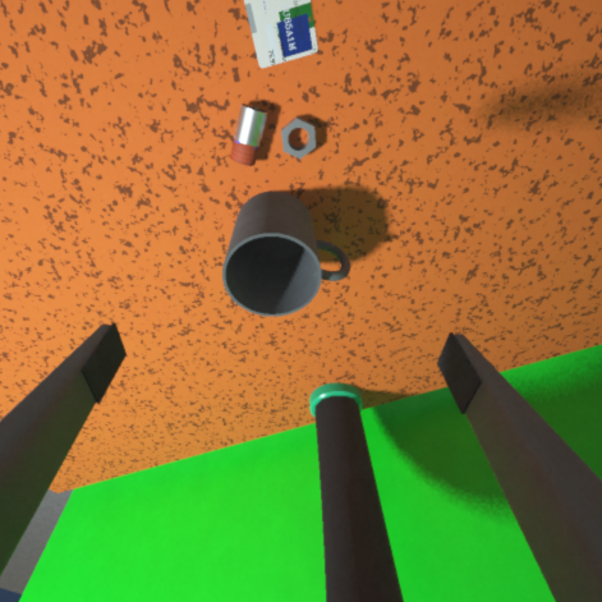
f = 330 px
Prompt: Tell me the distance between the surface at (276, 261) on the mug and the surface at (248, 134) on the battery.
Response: About 15.4 centimetres apart.

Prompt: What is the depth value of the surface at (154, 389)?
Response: The camera is 55.1 centimetres from the surface at (154, 389).

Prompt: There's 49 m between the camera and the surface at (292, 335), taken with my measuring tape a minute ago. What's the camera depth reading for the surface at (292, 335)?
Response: Roughly 49 centimetres. The 49 m figure must have the wrong number or unit.

